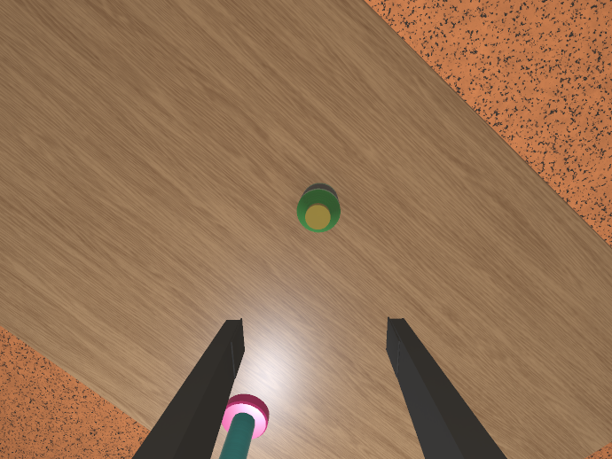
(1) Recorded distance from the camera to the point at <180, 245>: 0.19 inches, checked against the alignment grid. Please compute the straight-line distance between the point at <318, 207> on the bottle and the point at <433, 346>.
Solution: 13.8 inches
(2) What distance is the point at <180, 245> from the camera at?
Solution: It looks closer to 19.7 inches, so I'd double-check that 0.19 inches.
